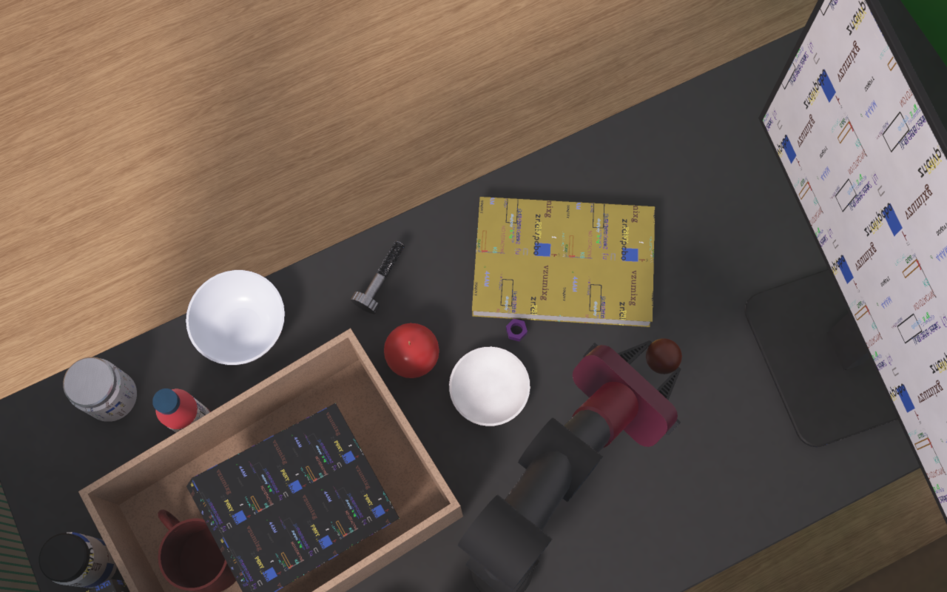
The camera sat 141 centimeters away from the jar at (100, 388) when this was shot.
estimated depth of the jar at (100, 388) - 141 centimeters
